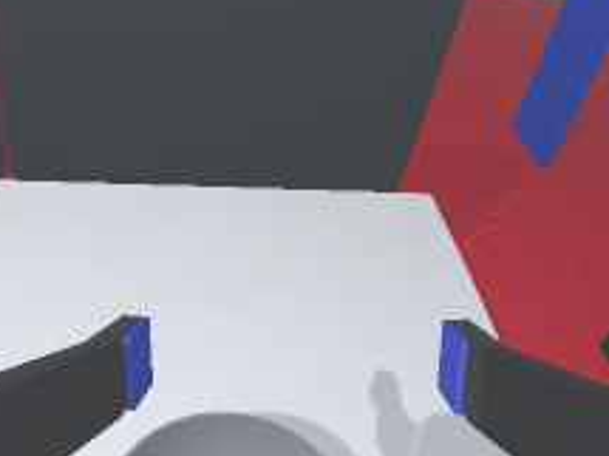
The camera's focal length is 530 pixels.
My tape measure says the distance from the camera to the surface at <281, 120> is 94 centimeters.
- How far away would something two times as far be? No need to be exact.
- 188 centimeters
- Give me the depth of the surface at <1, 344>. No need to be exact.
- Approx. 56 centimeters
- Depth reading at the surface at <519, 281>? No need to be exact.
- Approx. 213 centimeters
